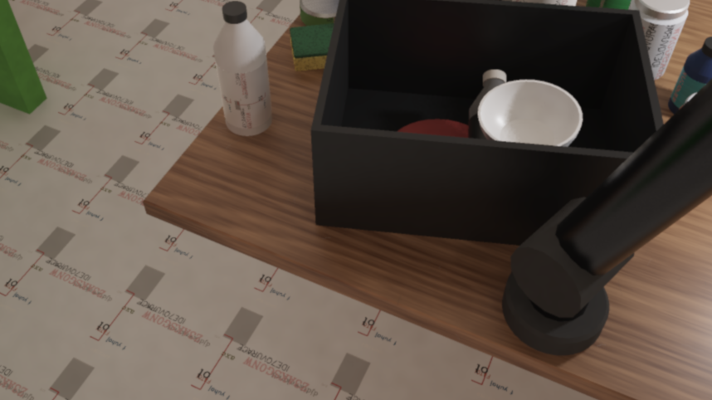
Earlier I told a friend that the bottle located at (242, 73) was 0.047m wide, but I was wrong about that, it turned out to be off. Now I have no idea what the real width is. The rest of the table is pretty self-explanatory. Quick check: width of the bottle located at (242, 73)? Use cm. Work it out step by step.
Depth: about 98.7 cm
Edge pixels: (217, 72), (267, 64)
Size in the image = sqrt((267 - 217)^2 + (72 - 64)^2) = 51 px
Focal length: about 770 px
True size = depth * size in the image / focal length = 98.7 * 51 / 770 = 6.5 cm
